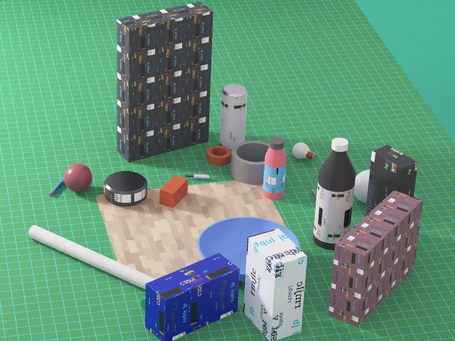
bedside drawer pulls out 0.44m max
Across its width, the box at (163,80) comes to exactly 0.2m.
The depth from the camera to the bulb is 2.96m.
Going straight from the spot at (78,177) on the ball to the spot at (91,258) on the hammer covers 0.25m.
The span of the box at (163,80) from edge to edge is 0.2m.
